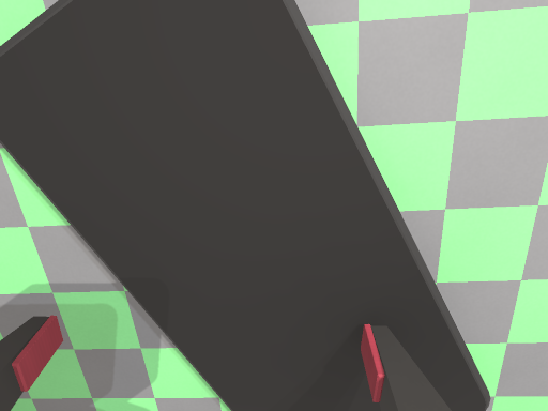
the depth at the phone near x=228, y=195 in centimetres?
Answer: Around 8.8 cm.
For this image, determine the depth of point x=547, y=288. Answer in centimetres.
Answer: It's about 10.3 cm away.
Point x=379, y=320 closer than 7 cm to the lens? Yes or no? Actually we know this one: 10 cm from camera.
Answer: no
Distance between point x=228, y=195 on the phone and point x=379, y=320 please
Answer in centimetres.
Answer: It comes to 5.1 cm.
